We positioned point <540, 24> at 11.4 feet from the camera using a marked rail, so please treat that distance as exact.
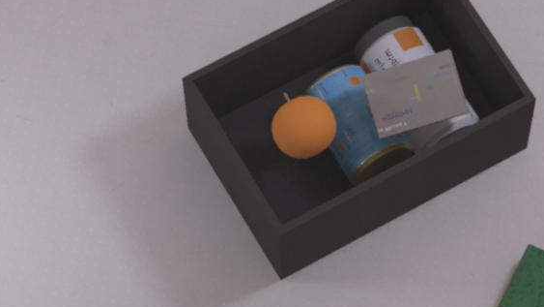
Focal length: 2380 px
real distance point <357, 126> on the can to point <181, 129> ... 0.9 feet.
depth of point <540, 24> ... 11.4 feet.
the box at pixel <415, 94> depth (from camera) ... 10.6 feet.
